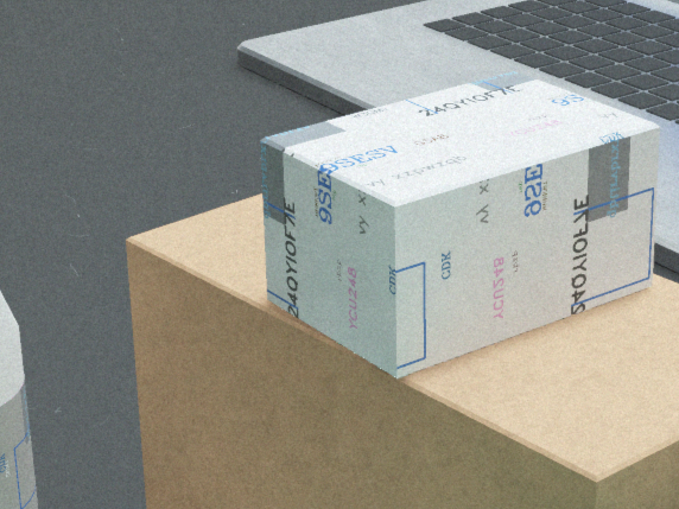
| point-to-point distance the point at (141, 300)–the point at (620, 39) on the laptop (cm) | 52 |
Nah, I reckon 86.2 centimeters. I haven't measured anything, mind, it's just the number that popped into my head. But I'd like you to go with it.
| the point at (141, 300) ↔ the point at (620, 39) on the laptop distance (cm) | 52 |
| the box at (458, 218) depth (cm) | 39.7 |
